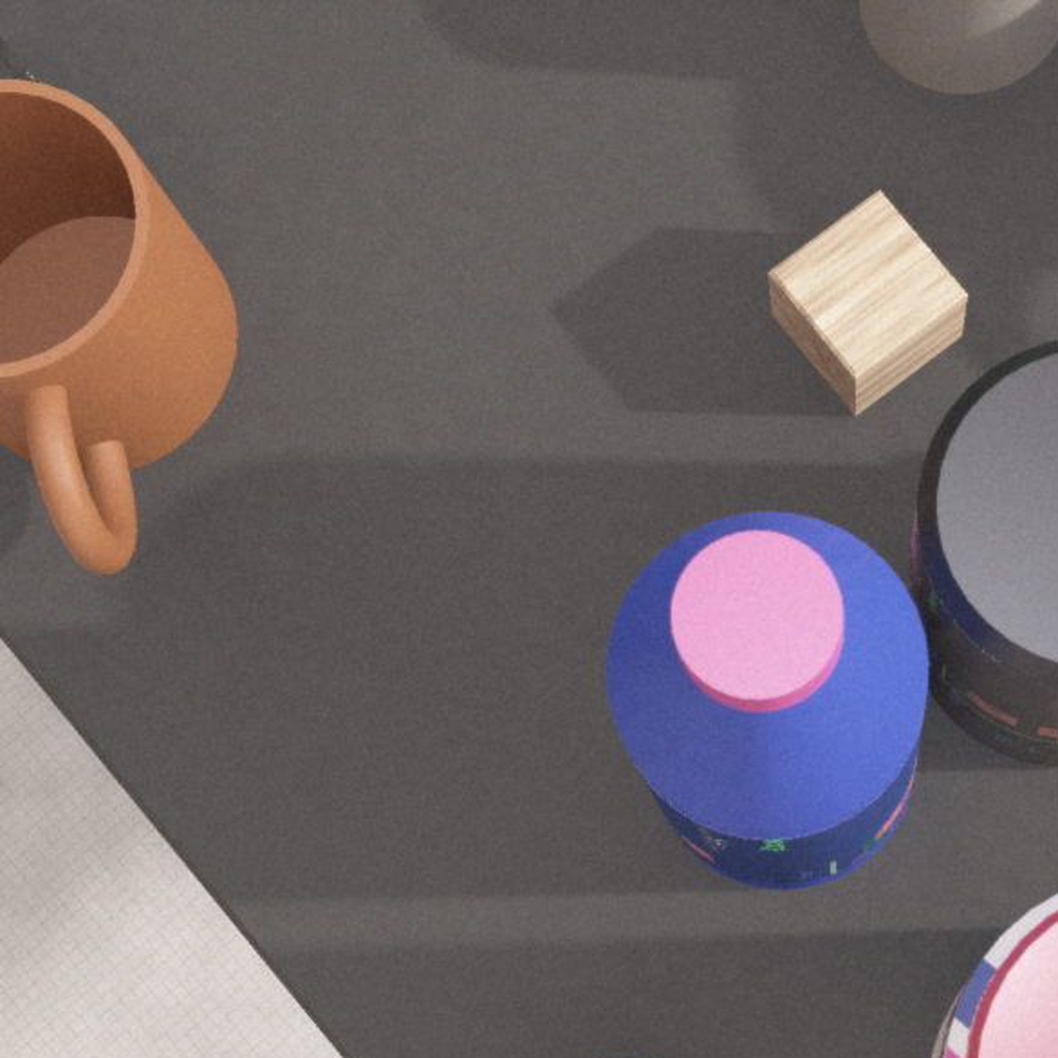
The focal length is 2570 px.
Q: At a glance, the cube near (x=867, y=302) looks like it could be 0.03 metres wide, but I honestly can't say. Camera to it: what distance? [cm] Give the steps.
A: Real size ≈ 4.0 cm
Edge pixels: (803, 351), (931, 253)
Size in the image = √((931 - 803)² + (351 - 253)²) = 161 px
Depth = focal length · real size / size in the image = 2570 · 4.0 / 161 = 63.9 cm
